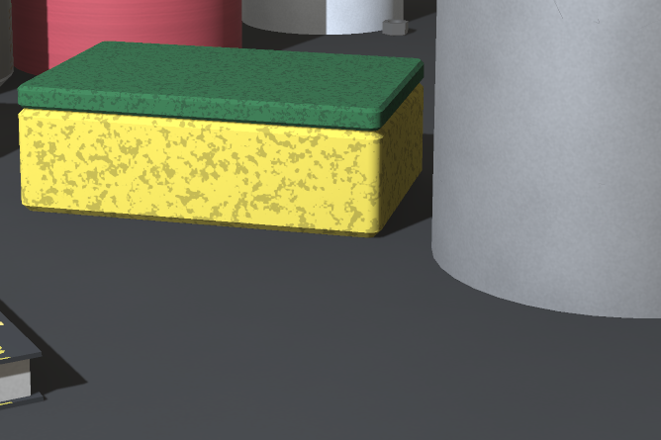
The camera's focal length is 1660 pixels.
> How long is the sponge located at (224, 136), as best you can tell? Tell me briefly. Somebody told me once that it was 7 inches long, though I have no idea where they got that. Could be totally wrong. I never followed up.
Somewhere around 4.4 inches.
